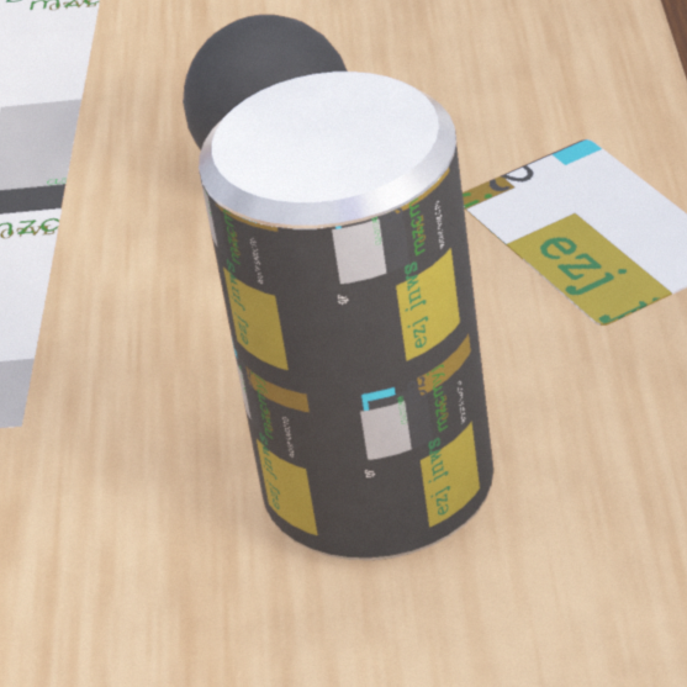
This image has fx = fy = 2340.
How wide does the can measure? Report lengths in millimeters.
64 mm
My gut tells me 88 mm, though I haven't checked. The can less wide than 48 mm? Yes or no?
no
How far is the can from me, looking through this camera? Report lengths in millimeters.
585 mm
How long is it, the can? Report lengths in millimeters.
133 mm
